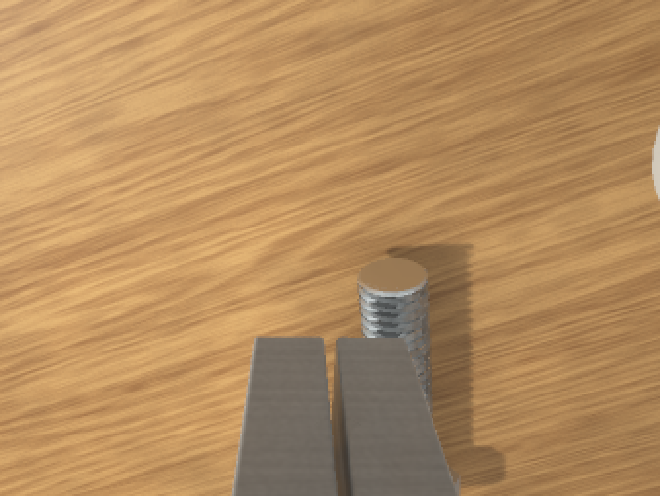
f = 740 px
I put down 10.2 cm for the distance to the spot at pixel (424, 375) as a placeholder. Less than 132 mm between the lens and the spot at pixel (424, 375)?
no
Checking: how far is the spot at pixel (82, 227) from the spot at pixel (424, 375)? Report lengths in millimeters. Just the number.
109
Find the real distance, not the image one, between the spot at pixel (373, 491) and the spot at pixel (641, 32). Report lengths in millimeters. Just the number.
164
